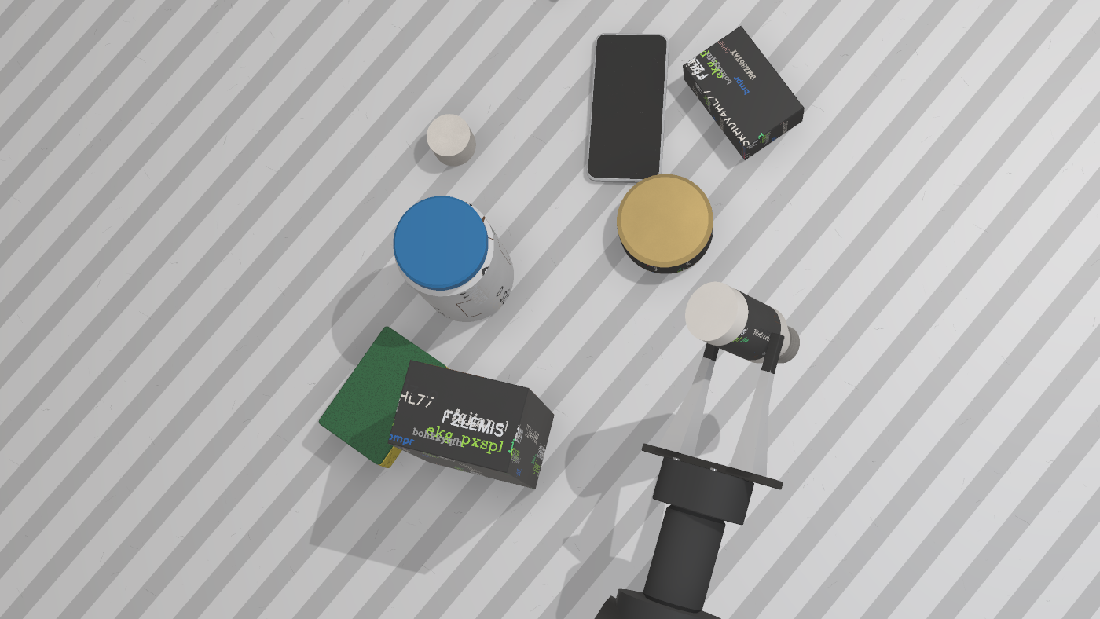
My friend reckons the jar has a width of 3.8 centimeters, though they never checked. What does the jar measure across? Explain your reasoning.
Distance ≈ 117.8 cm
Edges: (419, 293), (489, 223)
Size in the image = √((489 − 419)² + (293 − 223)²) = 99 px
Focal length ≈ 1430 px
Actual size = distance × size in the image / focal length = 117.8 × 99 / 1430 = 8.2 cm
